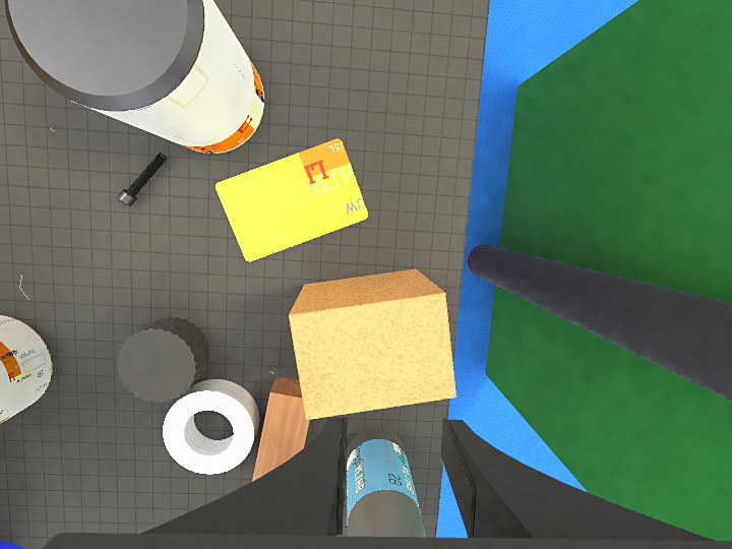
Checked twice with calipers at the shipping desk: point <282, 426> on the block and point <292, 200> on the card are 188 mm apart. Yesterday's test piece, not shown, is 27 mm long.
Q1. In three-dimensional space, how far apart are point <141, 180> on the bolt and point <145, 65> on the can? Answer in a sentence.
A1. It comes to 172 mm.

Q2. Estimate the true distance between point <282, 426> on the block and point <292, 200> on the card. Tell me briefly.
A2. 188 mm

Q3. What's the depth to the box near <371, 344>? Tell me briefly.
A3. Depth: 262 mm.

